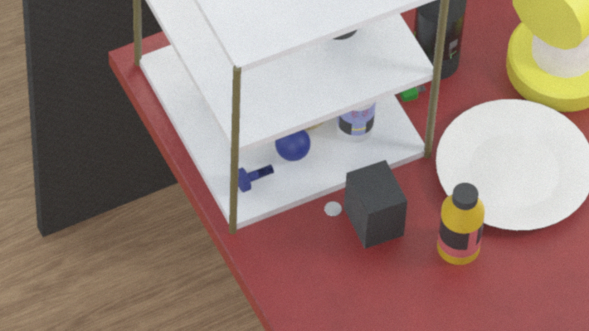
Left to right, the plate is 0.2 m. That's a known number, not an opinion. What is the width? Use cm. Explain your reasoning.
Actual span ≈ 20.0 cm (as stated)
No estimate is needed, so the answer is 20.0 cm.
